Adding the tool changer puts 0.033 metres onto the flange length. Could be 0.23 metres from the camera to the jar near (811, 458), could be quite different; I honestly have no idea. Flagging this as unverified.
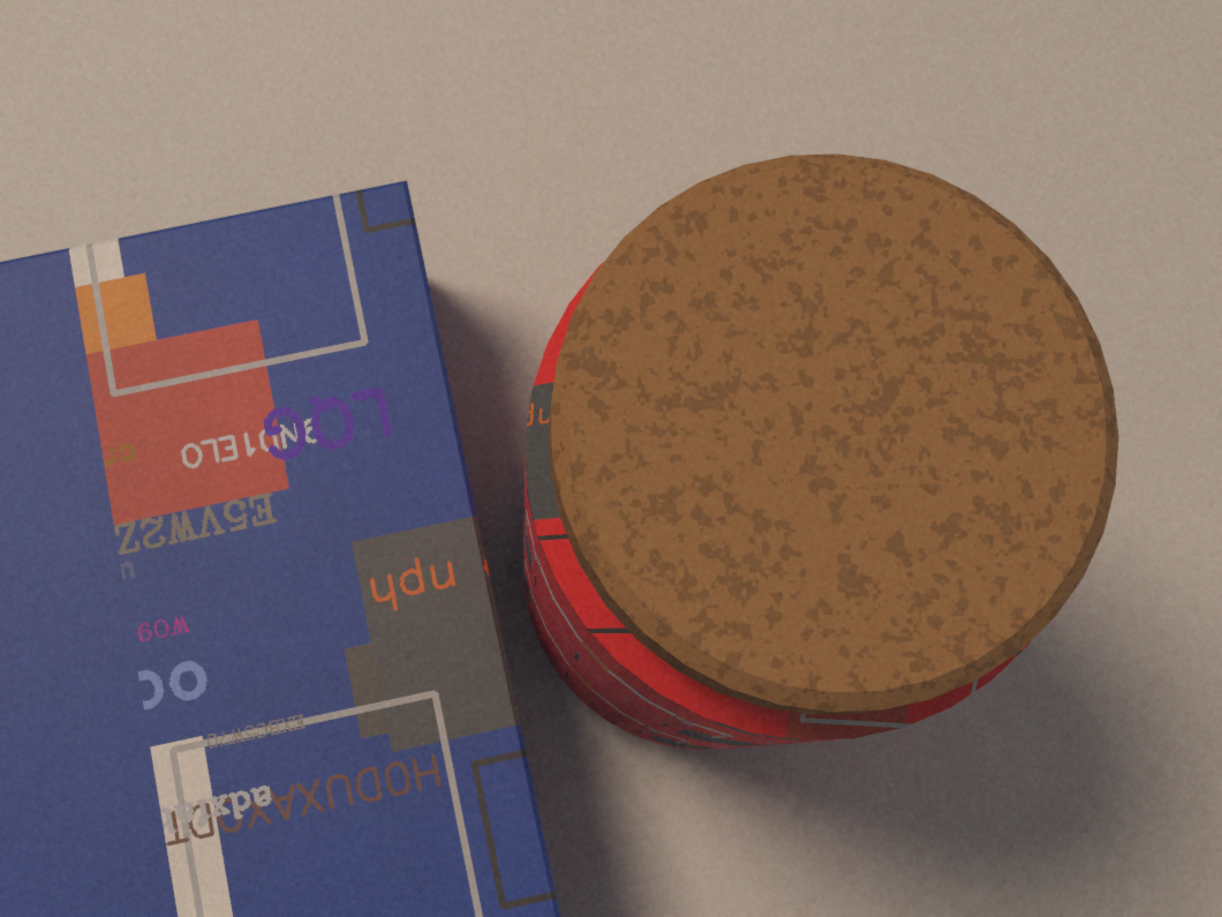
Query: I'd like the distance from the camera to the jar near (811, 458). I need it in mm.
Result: 191
